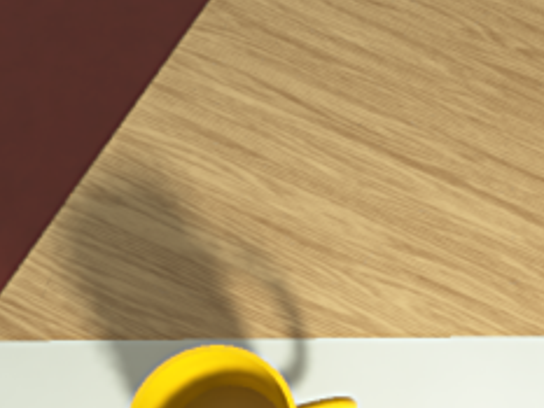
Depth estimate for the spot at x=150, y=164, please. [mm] Approximately 477 millimetres
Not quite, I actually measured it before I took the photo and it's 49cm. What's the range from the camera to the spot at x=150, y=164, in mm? 490 millimetres
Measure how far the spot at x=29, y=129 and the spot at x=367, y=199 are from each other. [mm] Approximately 1306 millimetres
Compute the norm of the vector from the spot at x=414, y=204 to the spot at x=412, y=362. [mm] Approximately 127 millimetres
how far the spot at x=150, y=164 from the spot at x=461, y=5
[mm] Approximately 315 millimetres
